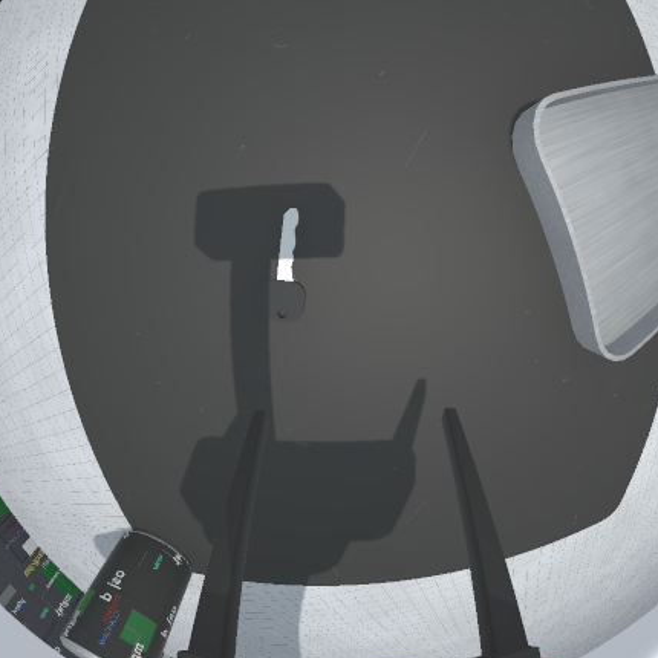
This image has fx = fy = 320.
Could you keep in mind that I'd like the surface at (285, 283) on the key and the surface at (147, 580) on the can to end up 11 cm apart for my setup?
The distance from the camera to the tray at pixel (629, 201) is 11.6 cm.
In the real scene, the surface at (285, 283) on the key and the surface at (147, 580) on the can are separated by 22.7 cm, point to point.
